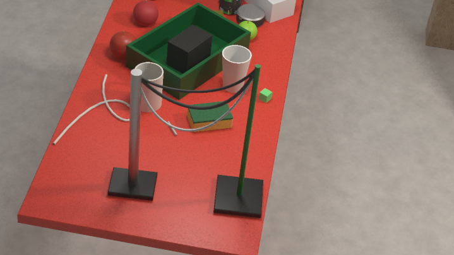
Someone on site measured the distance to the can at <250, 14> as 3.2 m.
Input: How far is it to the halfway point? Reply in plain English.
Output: Going by the figure you gave, it's 1.6 m.
